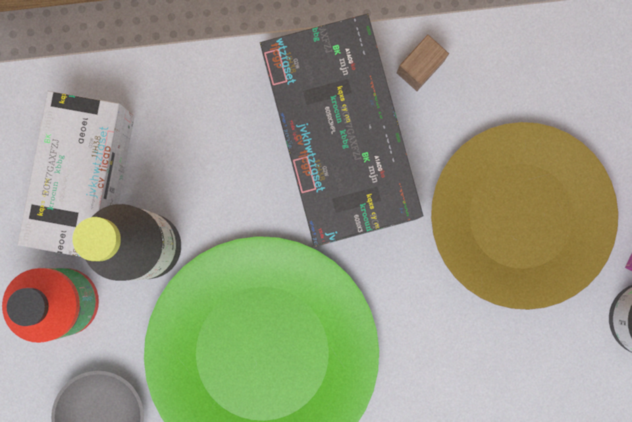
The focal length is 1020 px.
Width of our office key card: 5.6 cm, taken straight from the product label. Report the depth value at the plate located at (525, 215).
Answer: 93.1 cm
